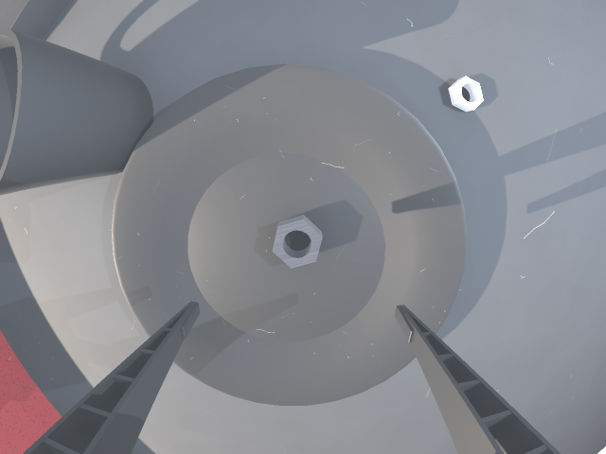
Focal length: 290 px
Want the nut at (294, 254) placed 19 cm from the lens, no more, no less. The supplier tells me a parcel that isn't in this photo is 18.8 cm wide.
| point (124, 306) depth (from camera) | 19.7 cm |
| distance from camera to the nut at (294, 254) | 17 cm |
